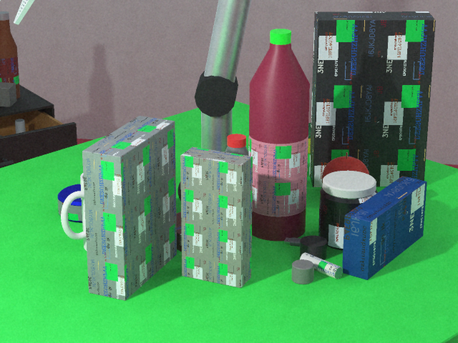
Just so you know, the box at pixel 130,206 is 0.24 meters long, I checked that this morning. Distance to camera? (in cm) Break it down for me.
Physical size = 24.0 cm (your figure)
Opposite edges: (128, 122), (131, 294)
Size in pixels = √((131 − 128)² + (294 − 122)²) = 172 px
Focal length ≈ 1130 px
Distance from the camera = focal length × physical size ÷ size in pixels = 1130 × 24.0 ÷ 172 = 157.7 cm
